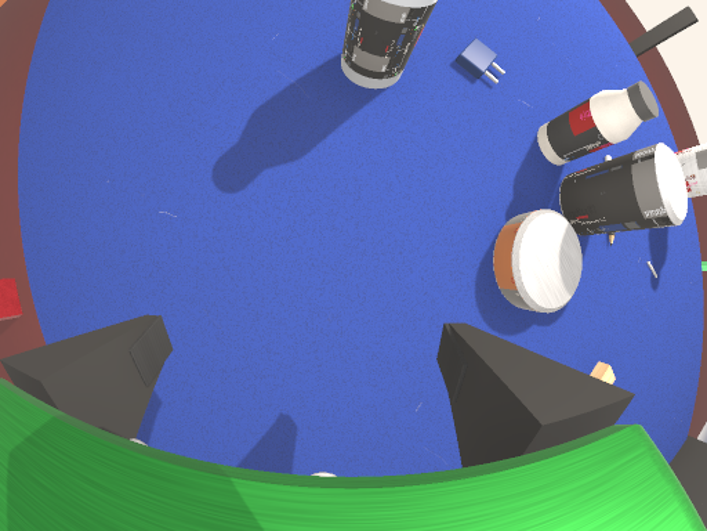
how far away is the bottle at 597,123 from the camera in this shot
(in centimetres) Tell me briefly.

Its depth is about 16.5 centimetres.

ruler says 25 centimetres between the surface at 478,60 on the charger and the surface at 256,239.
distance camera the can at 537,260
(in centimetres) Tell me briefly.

Depth: 19.5 centimetres.

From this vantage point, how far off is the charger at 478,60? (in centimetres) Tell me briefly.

That's 21.3 centimetres.

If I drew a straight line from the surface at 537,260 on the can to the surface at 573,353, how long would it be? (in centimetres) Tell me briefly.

I get 13.6 centimetres.

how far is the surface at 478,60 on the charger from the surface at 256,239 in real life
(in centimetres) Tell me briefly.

25 centimetres, going by the figure you gave.

